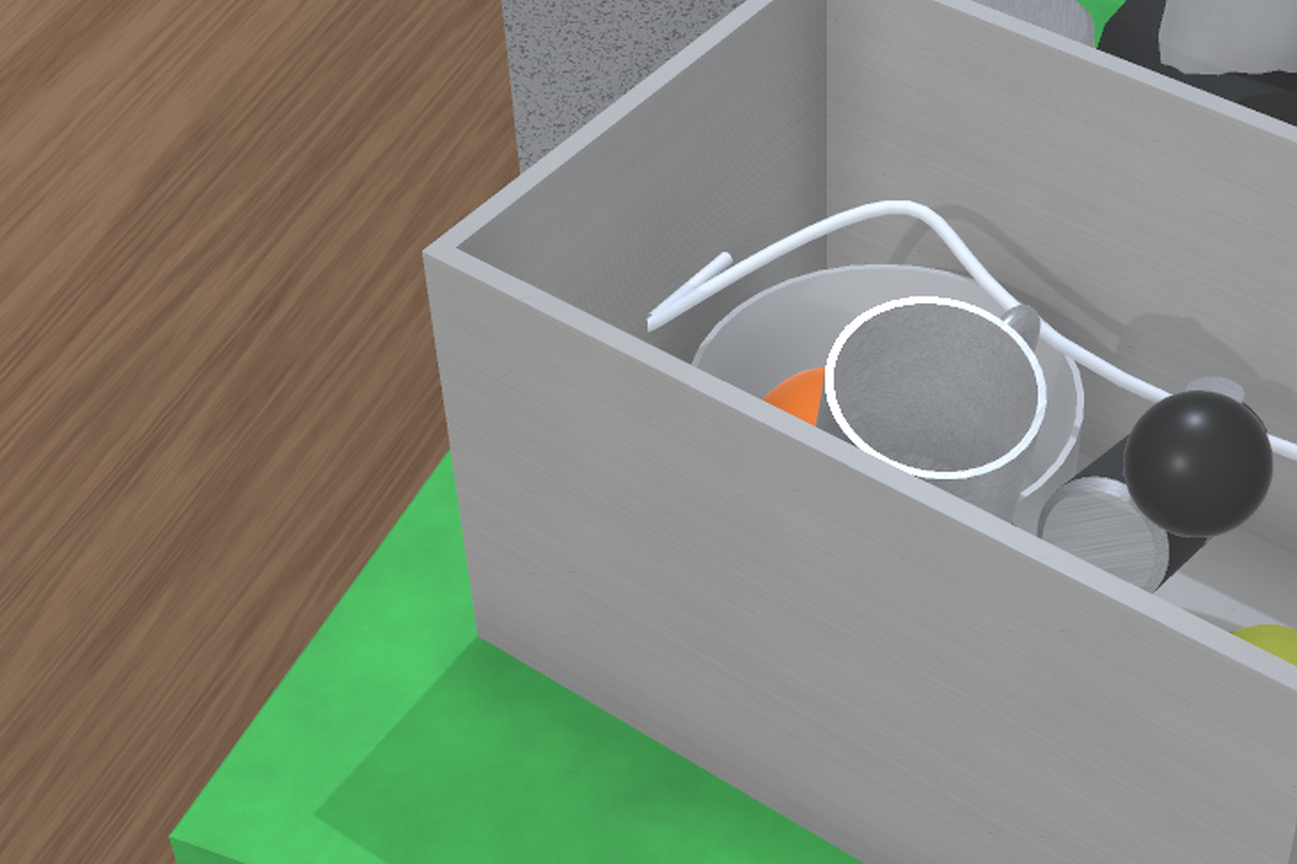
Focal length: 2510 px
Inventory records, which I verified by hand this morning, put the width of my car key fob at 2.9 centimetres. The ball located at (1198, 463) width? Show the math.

Distance from the camera ≈ 90.5 cm
Opposite edges: (1124, 463), (1273, 463)
Apparent size = 1273 - 1124 = 149 px
Real size = distance from the camera · apparent size / focal length = 90.5 · 149 / 2510 = 5.4 cm
